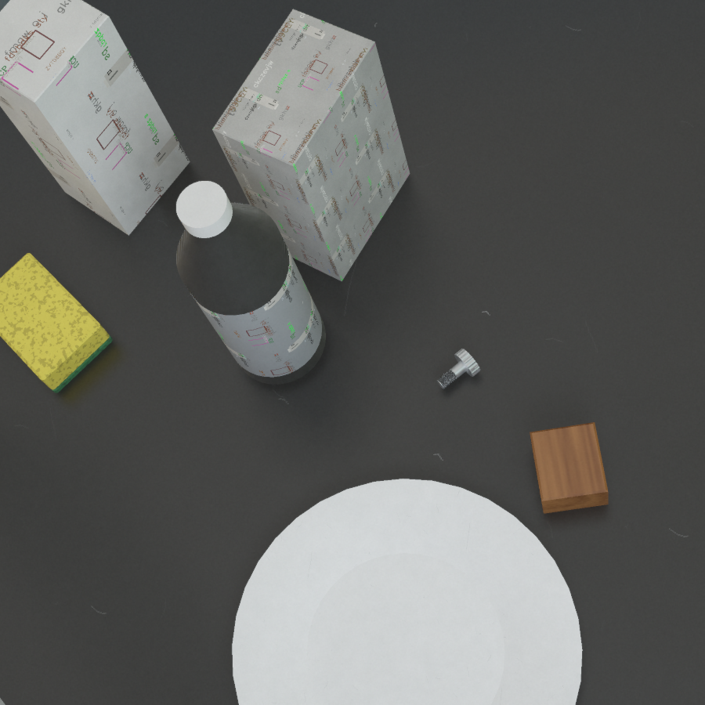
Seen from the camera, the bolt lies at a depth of 912 millimeters.
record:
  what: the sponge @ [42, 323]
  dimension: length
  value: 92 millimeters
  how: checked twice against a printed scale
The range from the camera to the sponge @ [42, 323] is 985 millimeters.
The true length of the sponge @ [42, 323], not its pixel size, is 92 millimeters.
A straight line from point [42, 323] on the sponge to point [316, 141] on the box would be 264 millimeters long.
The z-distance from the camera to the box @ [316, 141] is 832 millimeters.
